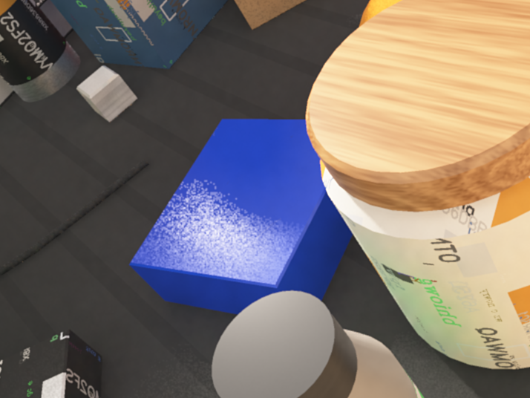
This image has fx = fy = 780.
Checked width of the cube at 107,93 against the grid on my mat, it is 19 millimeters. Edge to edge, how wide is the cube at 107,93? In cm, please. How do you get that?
Actual span = 1.9 cm (from the question)
No estimate is needed, so the answer is 1.9 cm.
